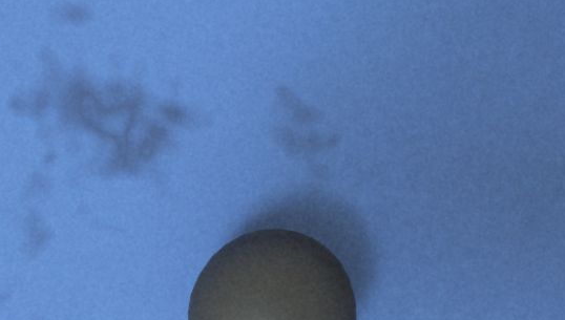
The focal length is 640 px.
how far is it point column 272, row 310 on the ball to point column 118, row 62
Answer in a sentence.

From point column 272, row 310 on the ball to point column 118, row 62 it is 0.084 meters.

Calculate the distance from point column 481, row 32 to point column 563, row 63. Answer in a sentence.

Taking depth into account, point column 481, row 32 and point column 563, row 63 are 0.026 meters apart.

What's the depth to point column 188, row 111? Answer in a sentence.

Point column 188, row 111 sits 0.185 meters from the camera.

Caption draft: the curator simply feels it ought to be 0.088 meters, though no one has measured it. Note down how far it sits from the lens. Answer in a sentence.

The distance between the lens and point column 188, row 111 is 0.185 meters.

